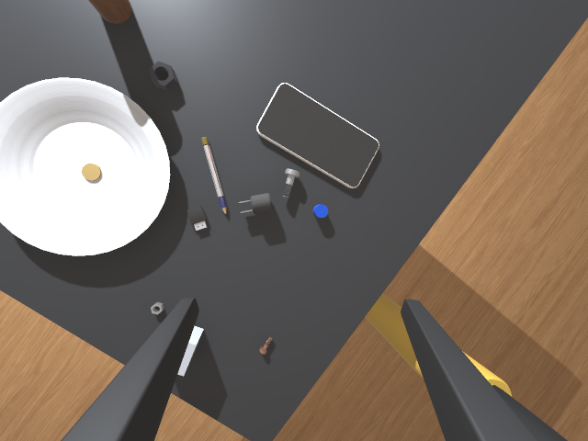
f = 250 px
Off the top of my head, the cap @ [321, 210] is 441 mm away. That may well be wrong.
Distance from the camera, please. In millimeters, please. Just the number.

337

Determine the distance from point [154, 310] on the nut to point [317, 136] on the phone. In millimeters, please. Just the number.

312

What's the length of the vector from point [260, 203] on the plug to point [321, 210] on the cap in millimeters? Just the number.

82

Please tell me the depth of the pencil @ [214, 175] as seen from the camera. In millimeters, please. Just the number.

324

